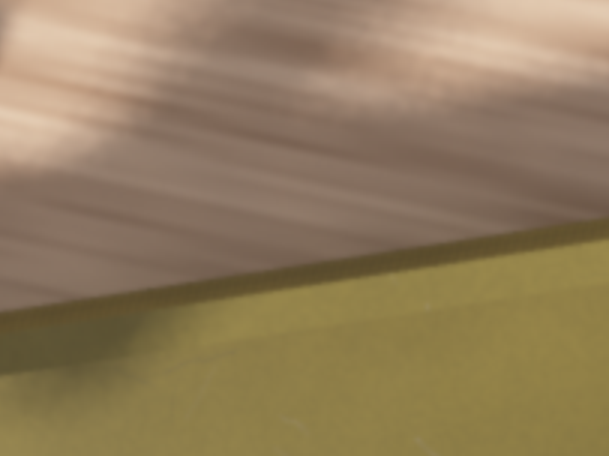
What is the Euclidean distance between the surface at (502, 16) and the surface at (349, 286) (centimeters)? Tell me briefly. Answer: I'd say 3.1 centimeters.
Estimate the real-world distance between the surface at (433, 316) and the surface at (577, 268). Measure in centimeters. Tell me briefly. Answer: That's roughly 1.6 centimeters.
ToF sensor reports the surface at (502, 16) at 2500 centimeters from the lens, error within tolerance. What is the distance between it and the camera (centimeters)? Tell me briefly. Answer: 2500 centimeters can't be right. It looks like about 16.2 centimeters.
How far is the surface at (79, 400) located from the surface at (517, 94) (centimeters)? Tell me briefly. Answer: 5.4 centimeters
